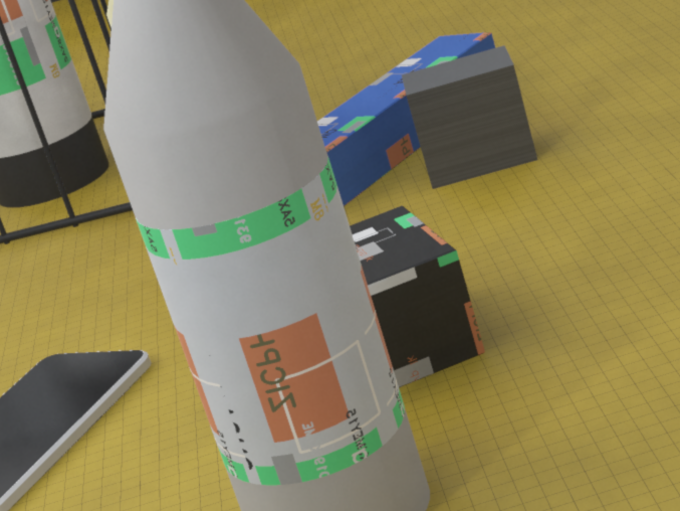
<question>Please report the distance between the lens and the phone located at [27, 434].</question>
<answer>Roughly 79.9 cm.</answer>
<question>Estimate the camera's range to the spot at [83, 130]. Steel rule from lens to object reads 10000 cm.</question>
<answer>It looks closer to 117.9 cm, so I'd double-check that 10000 cm.</answer>
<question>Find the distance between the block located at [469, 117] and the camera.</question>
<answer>Roughly 95.7 cm.</answer>
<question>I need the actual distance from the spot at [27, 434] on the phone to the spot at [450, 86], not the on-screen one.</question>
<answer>Roughly 32.7 cm.</answer>
